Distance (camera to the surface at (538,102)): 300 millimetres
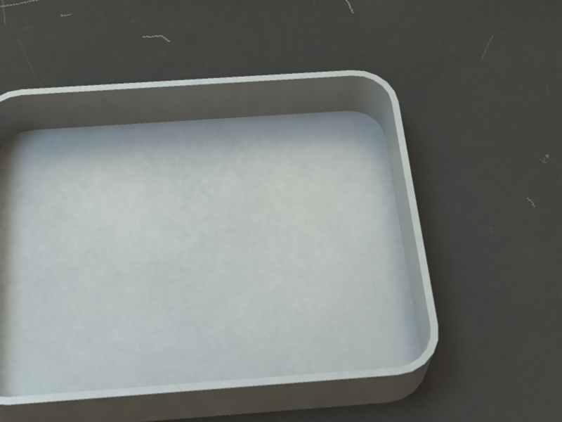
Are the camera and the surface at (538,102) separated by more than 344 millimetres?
No

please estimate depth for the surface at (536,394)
Roughly 256 millimetres

